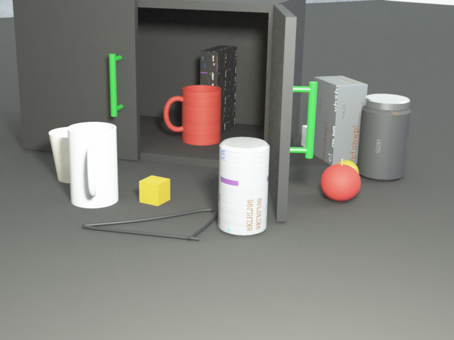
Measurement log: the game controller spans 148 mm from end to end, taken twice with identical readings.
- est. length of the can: 132 mm
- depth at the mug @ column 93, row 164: 943 mm
